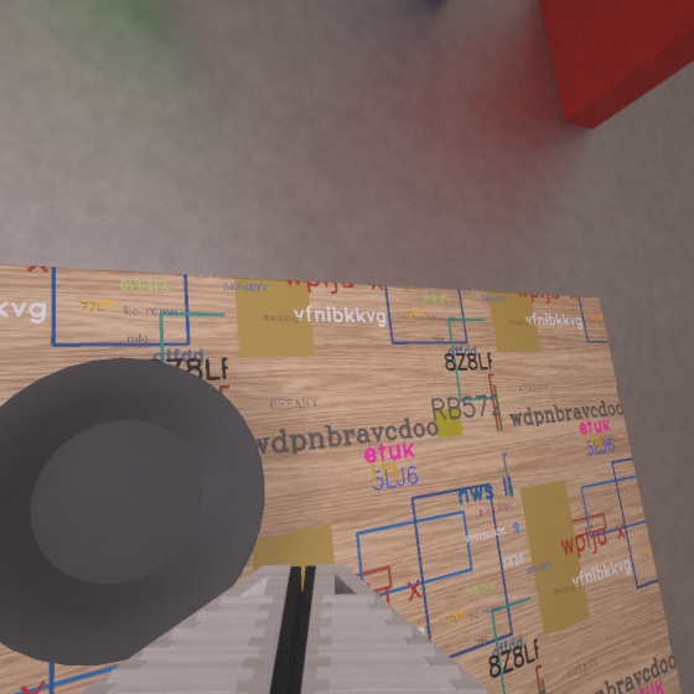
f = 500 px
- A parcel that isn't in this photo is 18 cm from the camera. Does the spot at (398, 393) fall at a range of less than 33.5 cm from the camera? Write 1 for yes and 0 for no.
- 0
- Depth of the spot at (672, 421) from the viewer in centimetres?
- about 183.2 cm
